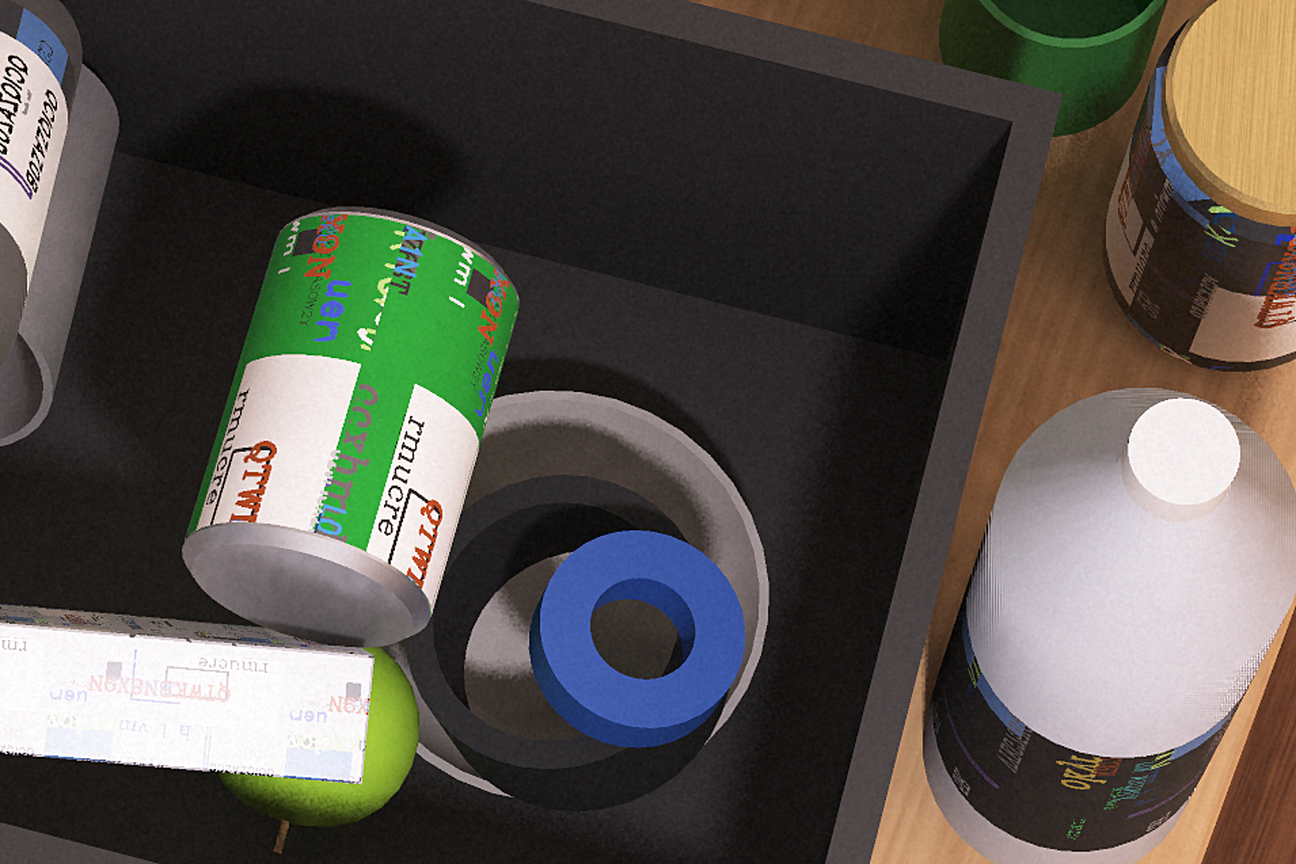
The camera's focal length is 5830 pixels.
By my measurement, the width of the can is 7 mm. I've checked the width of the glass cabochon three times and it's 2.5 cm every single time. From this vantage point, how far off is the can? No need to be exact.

165 cm.

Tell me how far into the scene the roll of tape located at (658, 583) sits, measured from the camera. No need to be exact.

175 cm.

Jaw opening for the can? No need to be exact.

It looks closer to 7 cm, so I'd double-check that 7 mm.

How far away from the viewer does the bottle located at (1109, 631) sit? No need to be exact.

161 cm.

